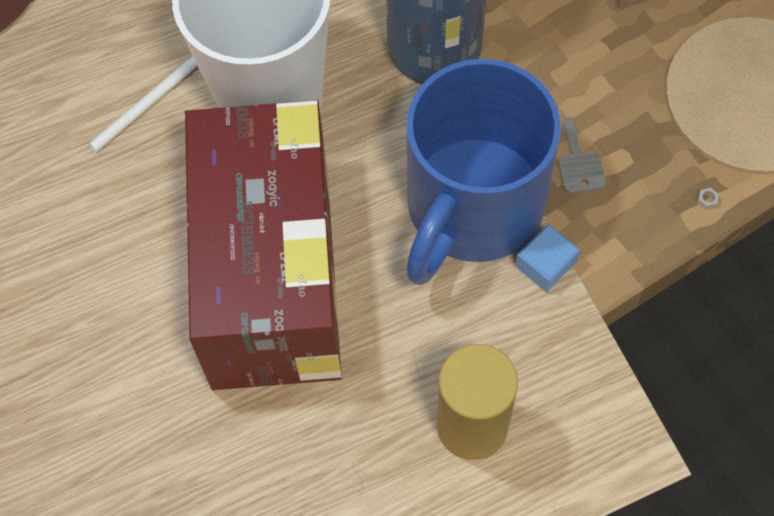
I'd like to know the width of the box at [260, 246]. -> 0.067 m
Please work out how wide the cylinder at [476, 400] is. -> 0.034 m
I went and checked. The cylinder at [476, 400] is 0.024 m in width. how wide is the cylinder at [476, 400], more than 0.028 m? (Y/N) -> N
